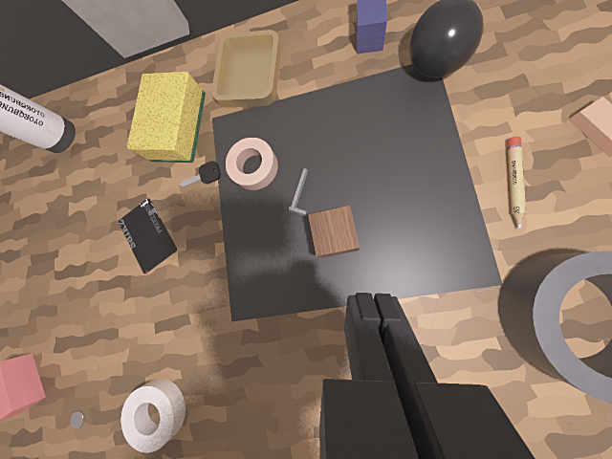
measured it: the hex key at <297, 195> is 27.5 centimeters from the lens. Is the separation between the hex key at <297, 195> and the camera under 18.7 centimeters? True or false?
false
